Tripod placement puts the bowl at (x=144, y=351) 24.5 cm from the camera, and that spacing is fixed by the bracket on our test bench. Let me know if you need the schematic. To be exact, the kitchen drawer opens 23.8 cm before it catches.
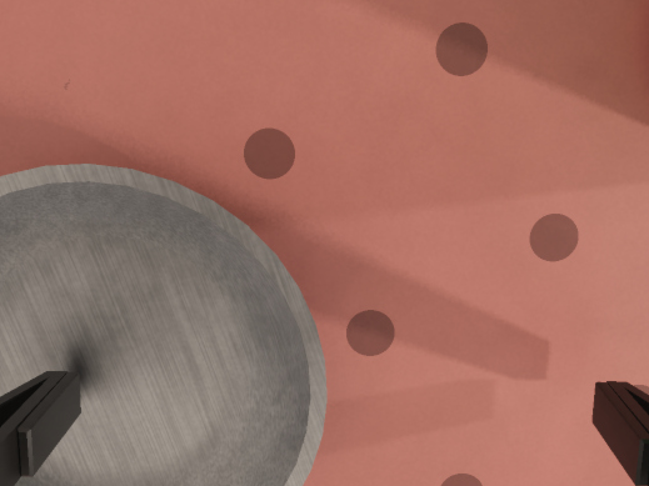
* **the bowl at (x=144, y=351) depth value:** 24.5 cm
